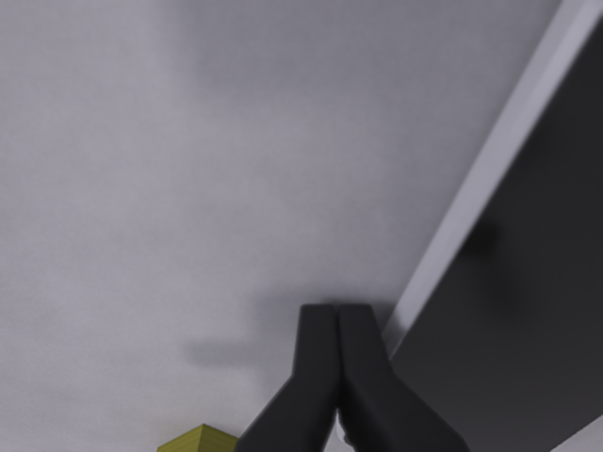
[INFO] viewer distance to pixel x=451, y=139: 2.9 in
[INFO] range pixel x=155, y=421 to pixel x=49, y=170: 4.1 in
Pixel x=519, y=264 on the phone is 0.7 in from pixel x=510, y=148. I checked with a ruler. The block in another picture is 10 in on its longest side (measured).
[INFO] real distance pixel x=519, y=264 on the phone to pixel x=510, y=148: 0.7 in
